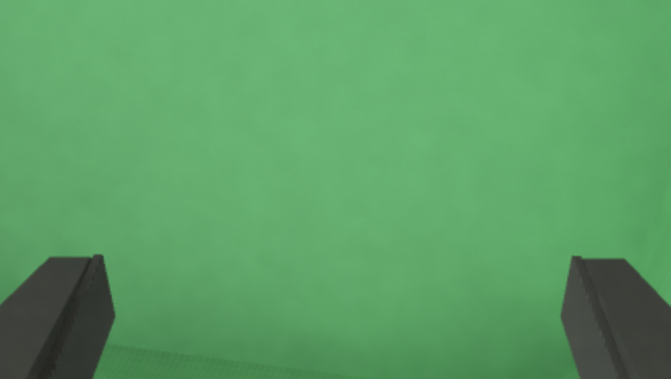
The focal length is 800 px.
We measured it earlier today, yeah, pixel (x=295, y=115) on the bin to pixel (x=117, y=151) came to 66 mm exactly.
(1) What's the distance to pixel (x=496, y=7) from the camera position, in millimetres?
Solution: 228 mm.
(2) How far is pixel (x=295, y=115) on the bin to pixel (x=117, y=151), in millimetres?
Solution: 66 mm
